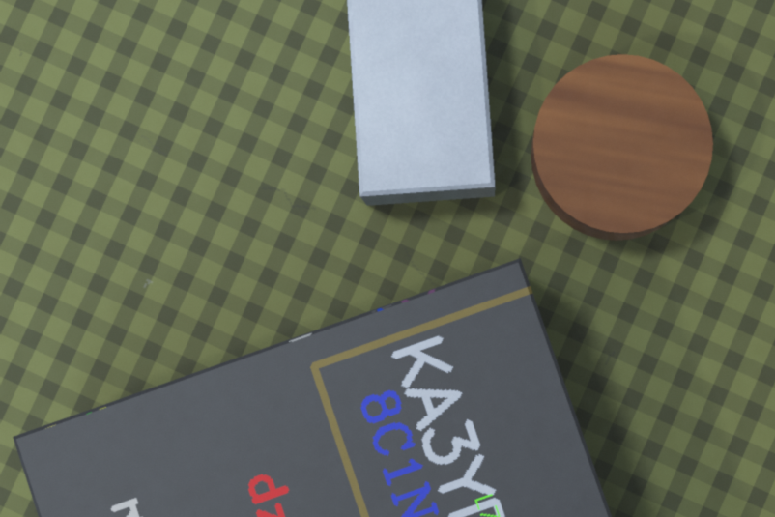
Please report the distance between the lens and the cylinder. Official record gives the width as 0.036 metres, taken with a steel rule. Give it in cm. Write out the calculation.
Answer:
Real size ≈ 3.6 cm (as stated)
Edge pixels: (553, 212), (685, 80)
Size in the image = √((685 - 553)² + (212 - 80)²) = 187 px
Focal length ≈ 2000 px
Distance = focal length · real size / size in the image = 2000 · 3.6 / 187 = 38.5 cm
